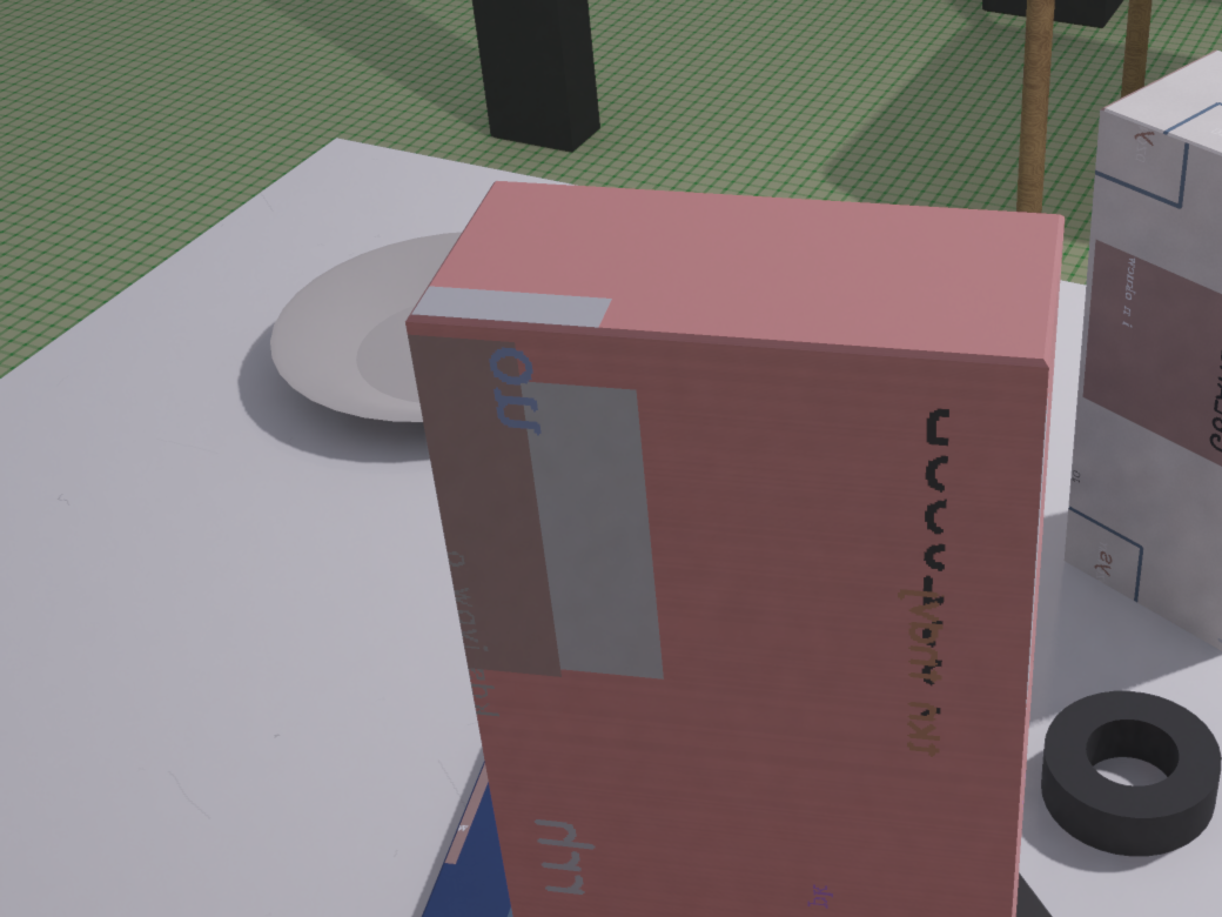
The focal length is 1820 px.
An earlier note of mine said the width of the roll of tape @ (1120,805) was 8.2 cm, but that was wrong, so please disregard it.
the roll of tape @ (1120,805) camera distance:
61.1 cm
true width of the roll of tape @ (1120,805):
5.9 cm
